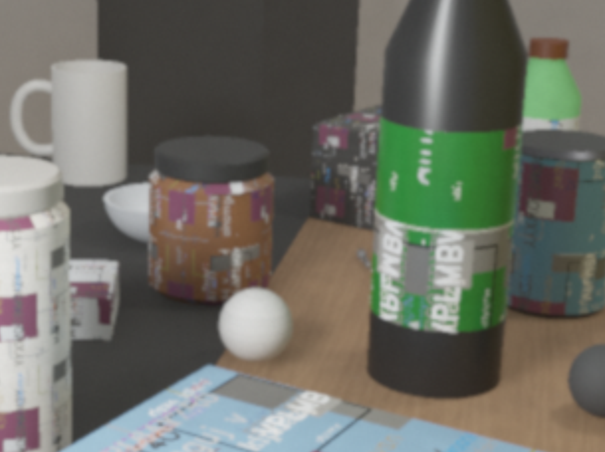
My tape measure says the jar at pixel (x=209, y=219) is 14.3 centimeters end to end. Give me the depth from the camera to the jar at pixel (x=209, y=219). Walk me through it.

Actual size ≈ 14.3 cm (as stated)
Opposite edges: (211, 137), (211, 304)
Size in pixels = 304 − 137 = 167 px
Focal length ≈ 1370 px
Depth = focal length × actual size / size in pixels = 1370 × 14.3 / 167 = 117.3 cm
